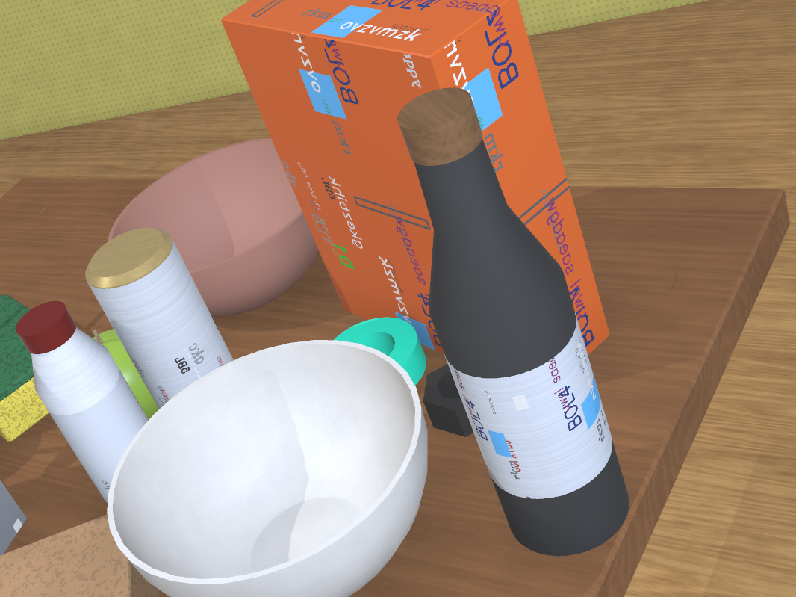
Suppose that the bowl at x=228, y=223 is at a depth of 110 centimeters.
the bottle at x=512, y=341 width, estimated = 7 centimeters
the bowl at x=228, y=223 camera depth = 110 centimeters
